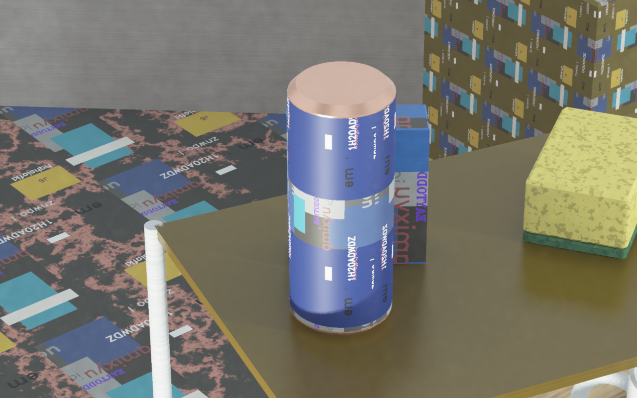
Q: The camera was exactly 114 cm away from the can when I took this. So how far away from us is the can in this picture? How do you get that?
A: Depth ≈ 114.0 cm, as given
Answer: 114.0 cm
